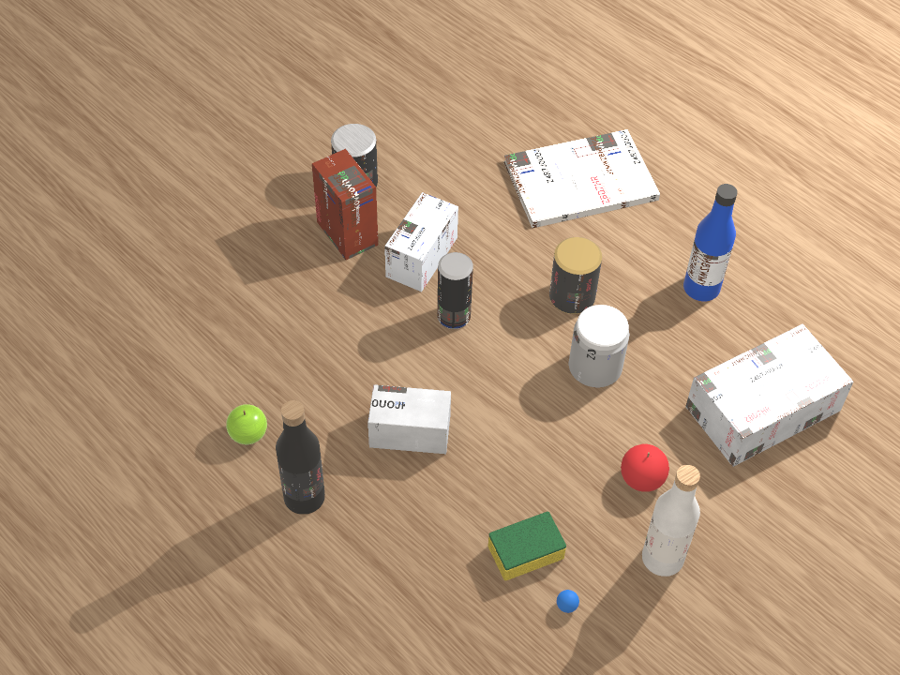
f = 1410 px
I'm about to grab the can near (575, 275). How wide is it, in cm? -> 7
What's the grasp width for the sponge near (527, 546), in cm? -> 7
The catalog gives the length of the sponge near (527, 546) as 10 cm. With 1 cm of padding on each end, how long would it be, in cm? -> 12
